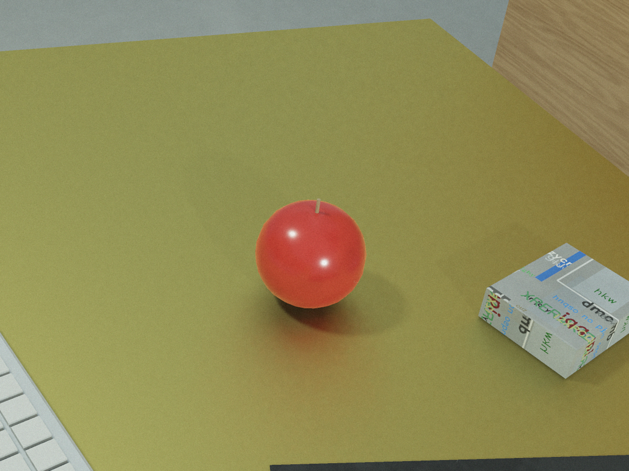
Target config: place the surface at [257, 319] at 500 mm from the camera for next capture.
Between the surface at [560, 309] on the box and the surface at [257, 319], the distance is 205 mm.
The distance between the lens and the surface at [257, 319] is 610 mm.
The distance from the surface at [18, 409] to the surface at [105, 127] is 344 mm.
